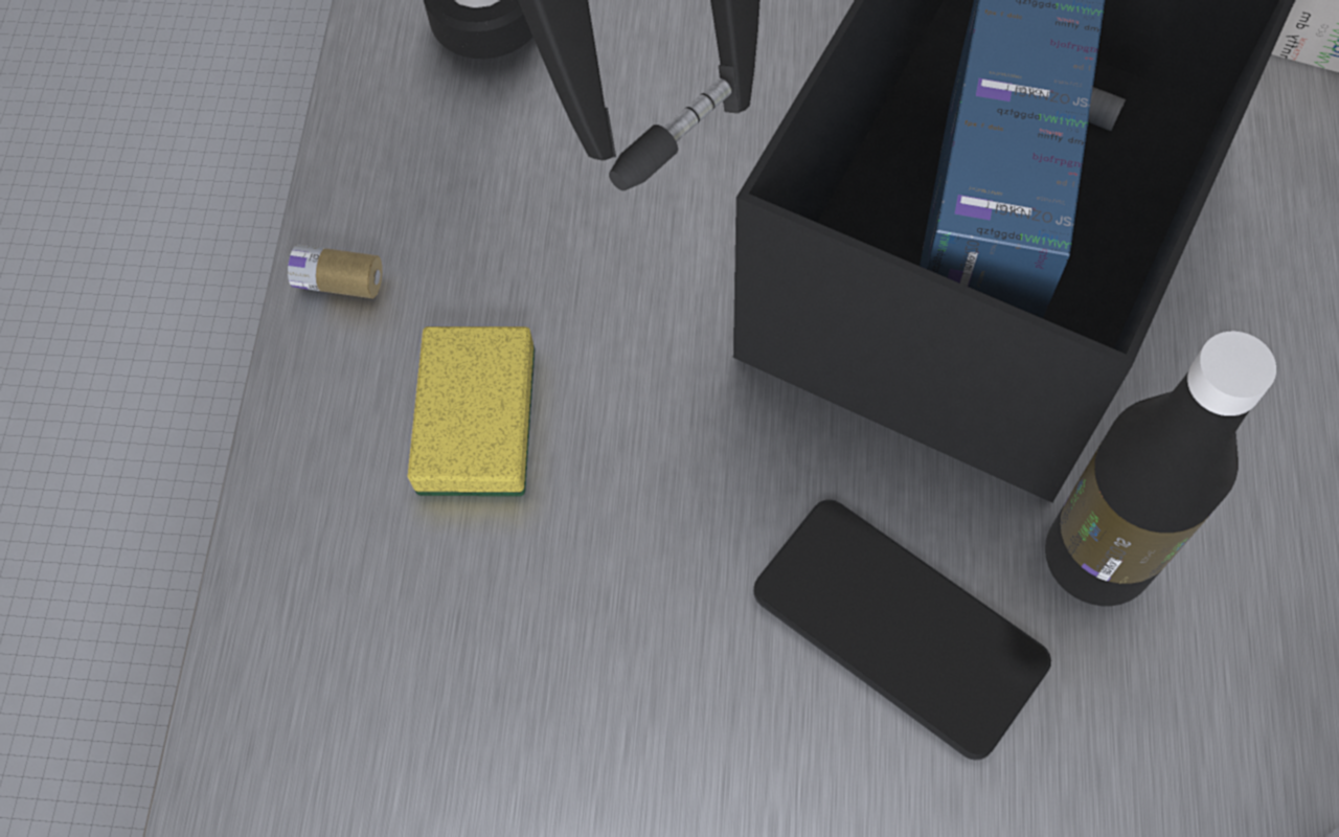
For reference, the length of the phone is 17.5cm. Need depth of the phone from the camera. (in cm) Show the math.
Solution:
Actual span ≈ 17.5 cm (given)
Edges: (784, 544), (1019, 712)
Span in the image = sqrt((1019 - 784)^2 + (712 - 544)^2) = 289 px
Focal length ≈ 1440 px
Depth = focal length * actual span / span in the image = 1440 * 17.5 / 289 = 87.2 cm
